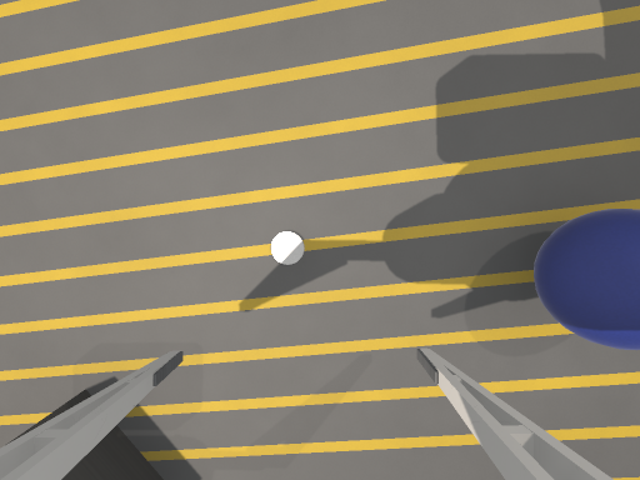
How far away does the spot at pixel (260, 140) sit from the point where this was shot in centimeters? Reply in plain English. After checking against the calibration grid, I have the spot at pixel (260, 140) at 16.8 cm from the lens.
It's 16.8 centimetres.
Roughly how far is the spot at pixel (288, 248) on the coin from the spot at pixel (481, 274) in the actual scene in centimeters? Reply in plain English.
Straight line: 10.1 centimetres.
